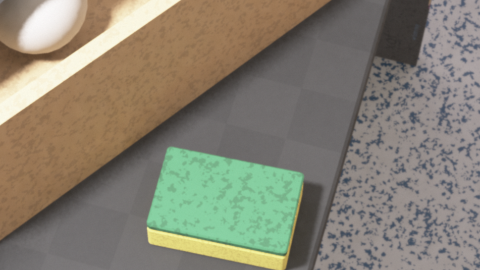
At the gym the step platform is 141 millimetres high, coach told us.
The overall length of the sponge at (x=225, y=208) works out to 86 millimetres.
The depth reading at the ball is 887 millimetres.
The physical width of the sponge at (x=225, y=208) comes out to 61 millimetres.
